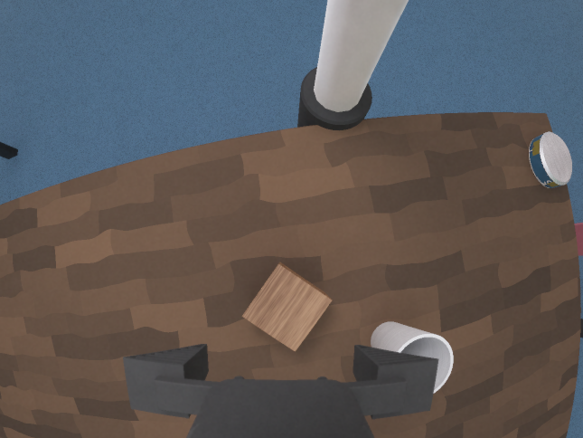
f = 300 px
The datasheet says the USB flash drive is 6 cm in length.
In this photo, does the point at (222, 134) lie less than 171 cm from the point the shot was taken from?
Yep

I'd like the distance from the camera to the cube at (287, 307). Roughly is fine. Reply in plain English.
Along the camera's viewing axis, the cube at (287, 307) is 28 cm out.

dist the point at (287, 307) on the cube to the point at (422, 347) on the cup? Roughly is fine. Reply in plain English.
The distance from the point at (287, 307) on the cube to the point at (422, 347) on the cup is 16 cm.

